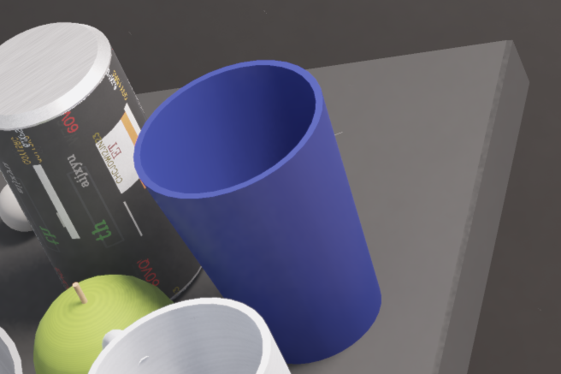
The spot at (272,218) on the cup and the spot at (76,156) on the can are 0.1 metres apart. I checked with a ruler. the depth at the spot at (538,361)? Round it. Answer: 1.8 metres
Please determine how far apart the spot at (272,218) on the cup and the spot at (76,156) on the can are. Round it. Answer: 0.1 metres
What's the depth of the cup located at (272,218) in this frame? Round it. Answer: 1.2 metres
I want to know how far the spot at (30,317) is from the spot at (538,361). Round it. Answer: 0.5 metres
